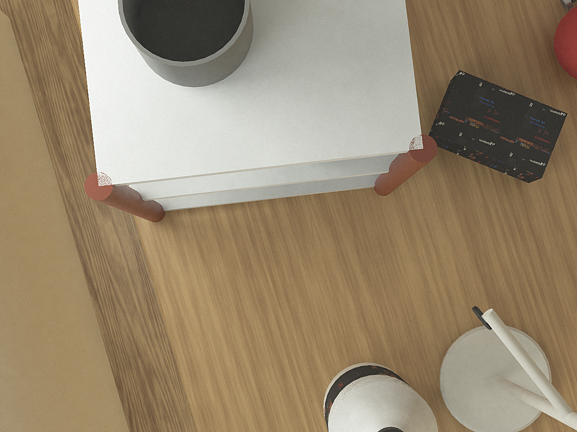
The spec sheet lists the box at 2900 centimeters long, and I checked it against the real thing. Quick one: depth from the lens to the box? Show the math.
2900 centimeters can't be right, so I'll go by the picture.
Real size ≈ 11.5 cm
Opposite edges: (440, 105), (552, 150)
Size in pixels = sqrt((552 - 440)^2 + (150 - 105)^2) = 121 px
Focal length ≈ 1280 px
Distance from the camera = focal length * real size / size in pixels = 1280 * 11.5 / 121 = 121.7 cm
